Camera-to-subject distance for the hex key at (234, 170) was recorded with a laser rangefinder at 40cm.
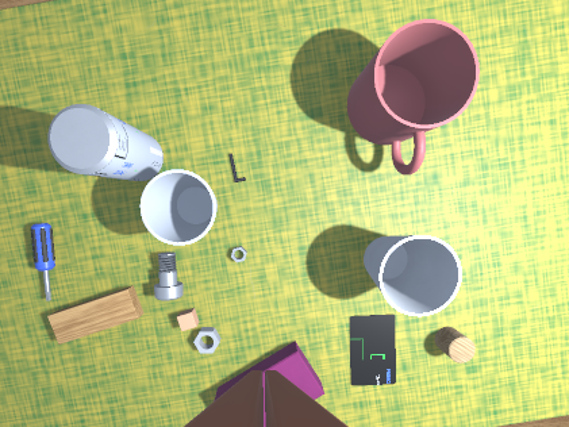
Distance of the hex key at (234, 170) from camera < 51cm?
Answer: Yep
